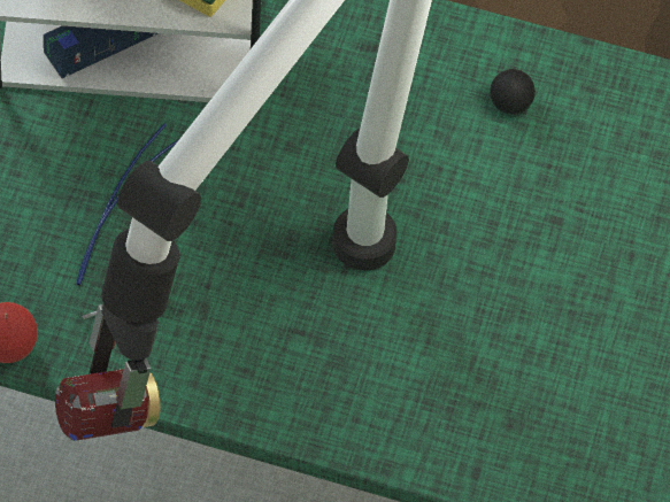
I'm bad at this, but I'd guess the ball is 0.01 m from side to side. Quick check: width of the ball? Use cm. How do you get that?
Depth ≈ 430.0 cm
Edges: (496, 107), (528, 75)
Apparent size = √((528 - 496)² + (107 - 75)²) = 45 px
Focal length ≈ 3450 px
Physical size = depth × apparent size / focal length = 430.0 × 45 / 3450 = 5.6 cm
